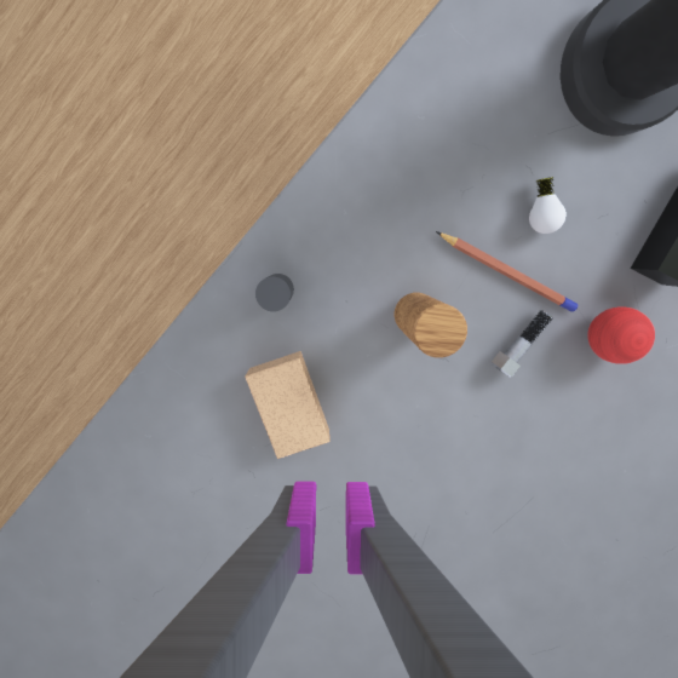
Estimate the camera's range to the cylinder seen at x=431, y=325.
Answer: About 27.4 cm.
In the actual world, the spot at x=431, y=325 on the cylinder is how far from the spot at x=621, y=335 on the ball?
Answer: Approximately 15.1 cm.
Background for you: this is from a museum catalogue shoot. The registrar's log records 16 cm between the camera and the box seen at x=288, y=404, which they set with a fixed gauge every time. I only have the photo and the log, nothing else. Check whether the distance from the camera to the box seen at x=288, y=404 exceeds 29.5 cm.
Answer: no
